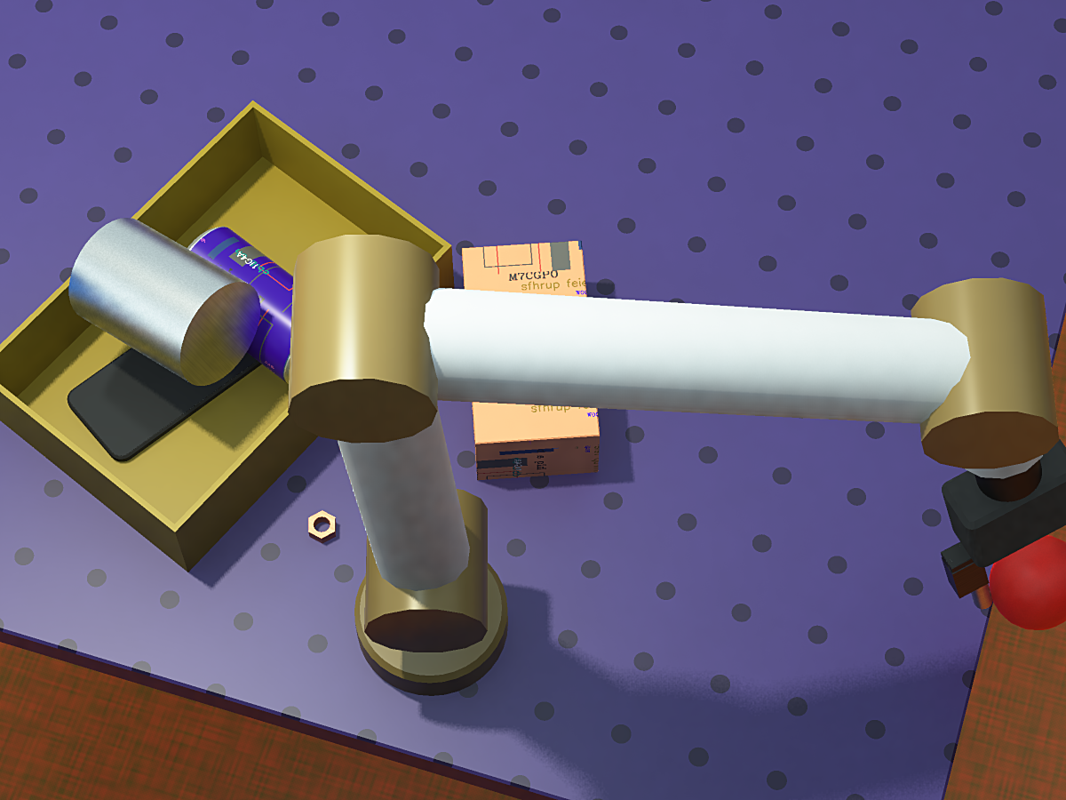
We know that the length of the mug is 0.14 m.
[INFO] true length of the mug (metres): 0.14
